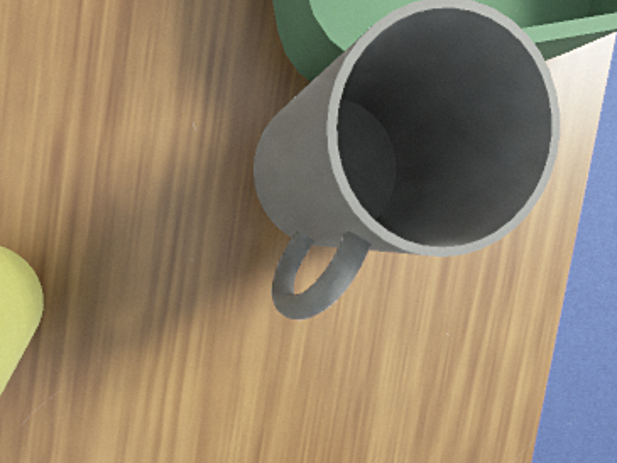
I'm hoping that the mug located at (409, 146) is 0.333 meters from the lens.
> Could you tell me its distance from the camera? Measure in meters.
The z-distance from the camera to the mug located at (409, 146) is 0.248 meters.
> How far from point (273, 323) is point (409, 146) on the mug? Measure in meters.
The straight-line distance between point (409, 146) on the mug and point (273, 323) is 0.111 meters.
